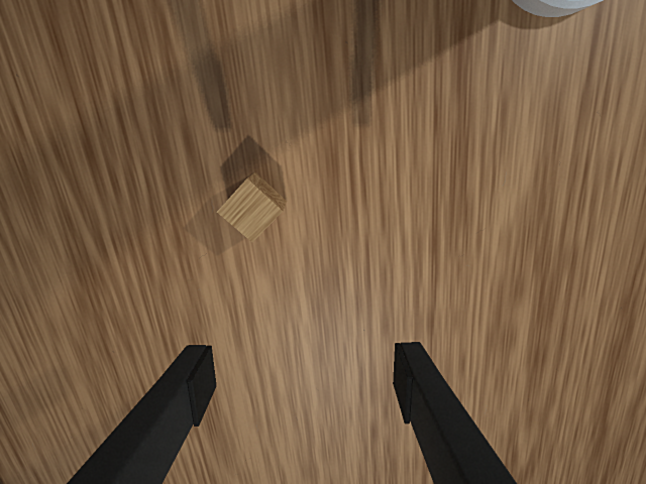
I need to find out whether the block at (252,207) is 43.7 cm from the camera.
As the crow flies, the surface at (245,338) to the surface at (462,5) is 29.3 cm.
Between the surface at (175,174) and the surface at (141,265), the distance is 8.1 cm.
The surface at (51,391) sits 31 cm from the camera.
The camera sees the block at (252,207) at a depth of 22.5 cm.
